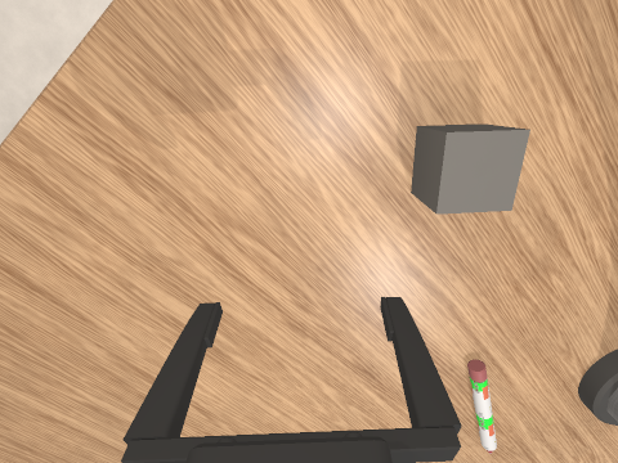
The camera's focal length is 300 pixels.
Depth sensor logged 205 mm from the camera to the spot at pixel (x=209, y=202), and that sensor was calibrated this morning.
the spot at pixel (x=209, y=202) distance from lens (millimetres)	205
